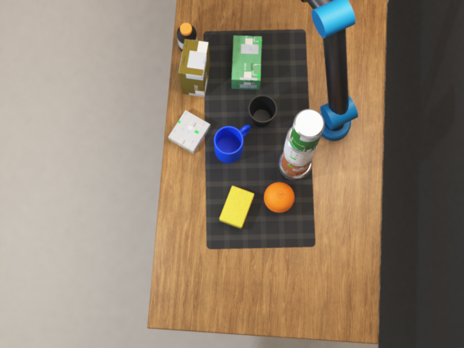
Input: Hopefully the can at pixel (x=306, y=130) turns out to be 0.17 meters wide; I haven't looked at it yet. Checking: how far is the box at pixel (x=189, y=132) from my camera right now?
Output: about 2.13 meters
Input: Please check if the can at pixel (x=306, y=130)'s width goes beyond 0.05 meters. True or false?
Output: true
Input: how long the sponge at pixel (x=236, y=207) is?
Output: about 0.1 meters
